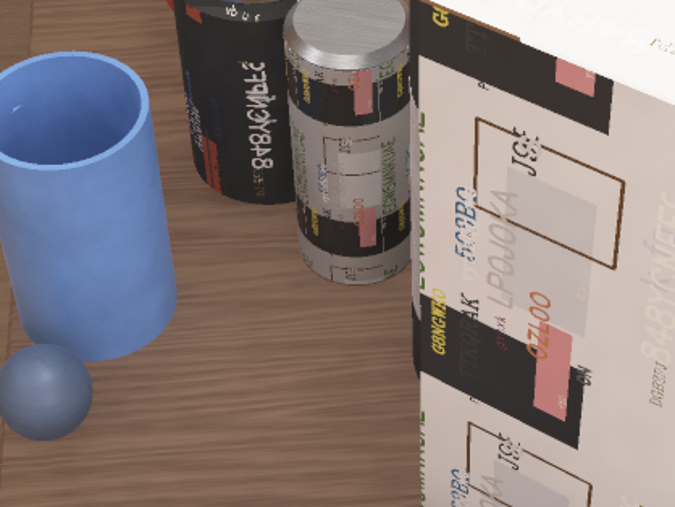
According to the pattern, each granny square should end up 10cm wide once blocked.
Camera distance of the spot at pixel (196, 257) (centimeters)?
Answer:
84.2
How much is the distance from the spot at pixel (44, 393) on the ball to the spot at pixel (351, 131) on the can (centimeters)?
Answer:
16.2
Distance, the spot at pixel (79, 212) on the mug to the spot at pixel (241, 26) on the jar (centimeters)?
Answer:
10.8
